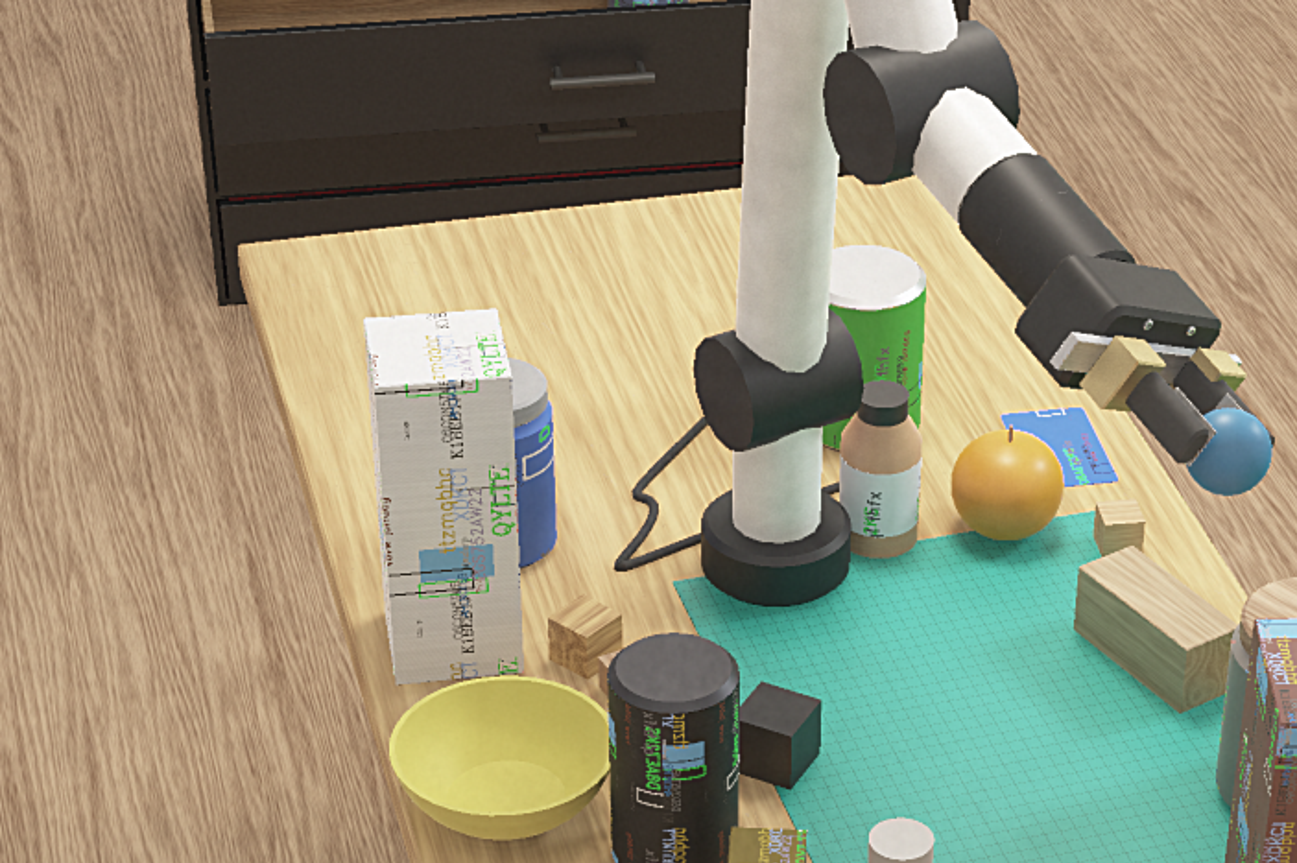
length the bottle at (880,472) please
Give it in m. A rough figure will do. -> 0.1
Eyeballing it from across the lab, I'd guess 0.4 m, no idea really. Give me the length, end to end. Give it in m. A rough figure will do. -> 0.1
